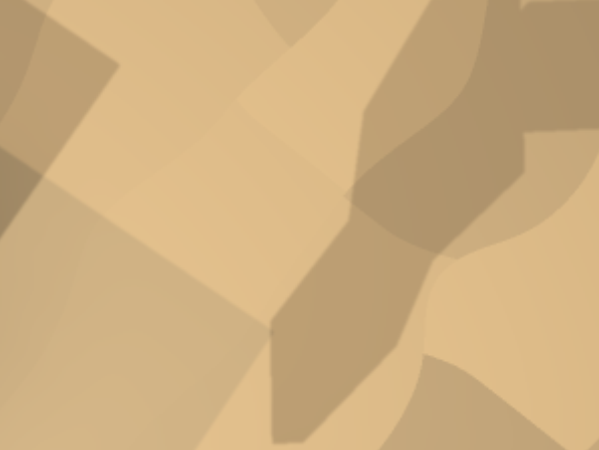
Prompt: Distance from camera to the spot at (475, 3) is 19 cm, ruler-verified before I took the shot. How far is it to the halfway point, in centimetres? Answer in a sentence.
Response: Going by the figure you gave, it's 9.5 cm.

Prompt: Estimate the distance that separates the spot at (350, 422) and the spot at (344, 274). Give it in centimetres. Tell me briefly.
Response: Straight line: 3.2 cm.

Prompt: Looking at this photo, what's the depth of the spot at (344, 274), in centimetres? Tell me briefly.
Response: Depth: 18.3 cm.

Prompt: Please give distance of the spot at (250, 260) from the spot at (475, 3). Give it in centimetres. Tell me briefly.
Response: Straight line: 7.5 cm.

